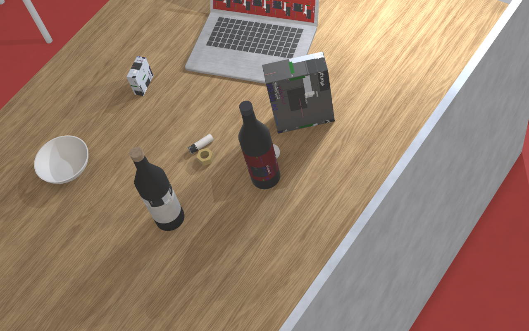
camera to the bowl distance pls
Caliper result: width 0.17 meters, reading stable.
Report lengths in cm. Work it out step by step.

Actual size ≈ 17.0 cm, as given
Edge pixels: (36, 172), (86, 147)
Size in pixels = √((86 - 36)² + (172 - 147)²) = 56 px
Focal length ≈ 780 px
Distance from the camera = focal length · actual size / size in pixels = 780 · 17.0 / 56 = 236.8 cm
